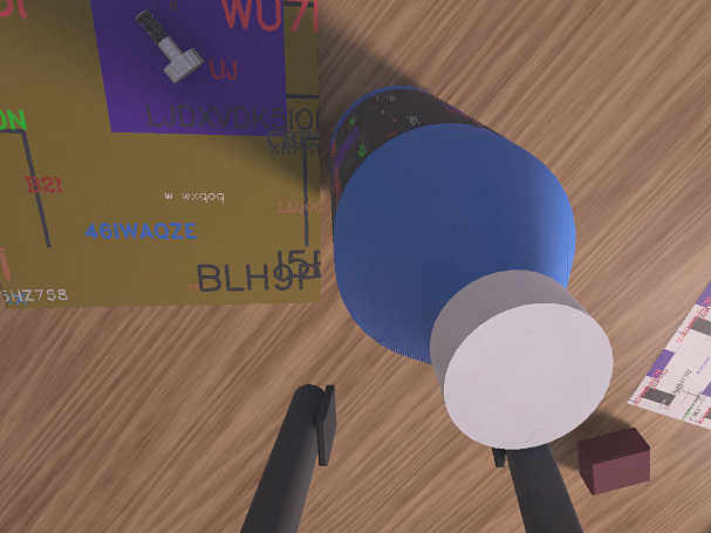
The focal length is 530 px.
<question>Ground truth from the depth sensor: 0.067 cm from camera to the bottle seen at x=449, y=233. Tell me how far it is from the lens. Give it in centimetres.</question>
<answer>About 10.8 cm, going by the photo. Is 0.067 cm a typo?</answer>
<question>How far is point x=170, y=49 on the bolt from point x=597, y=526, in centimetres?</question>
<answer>38.8 cm.</answer>
